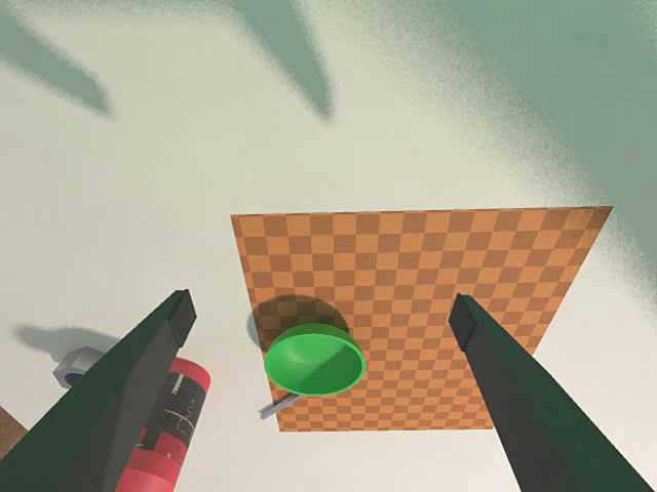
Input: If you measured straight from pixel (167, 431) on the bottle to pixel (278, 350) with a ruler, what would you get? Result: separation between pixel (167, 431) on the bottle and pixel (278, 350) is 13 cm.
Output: 13 cm
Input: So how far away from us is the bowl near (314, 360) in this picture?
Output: 35.5 cm
